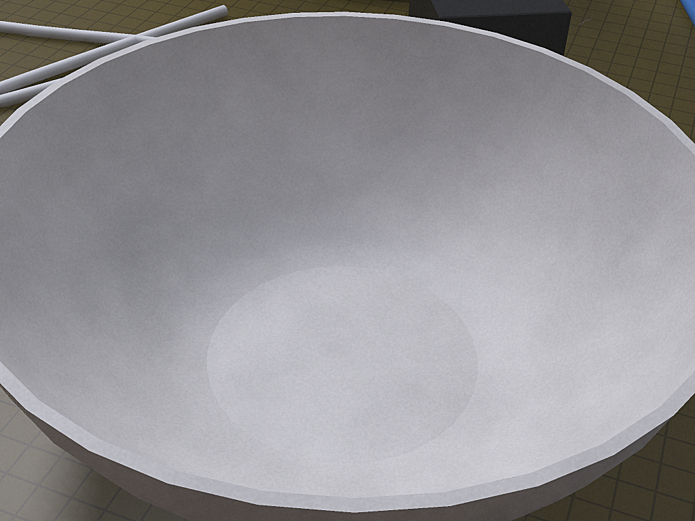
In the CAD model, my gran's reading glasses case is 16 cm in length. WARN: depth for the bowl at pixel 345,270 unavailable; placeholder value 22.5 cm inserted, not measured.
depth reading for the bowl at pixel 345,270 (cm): 30.6
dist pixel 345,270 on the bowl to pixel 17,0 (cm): 25.2
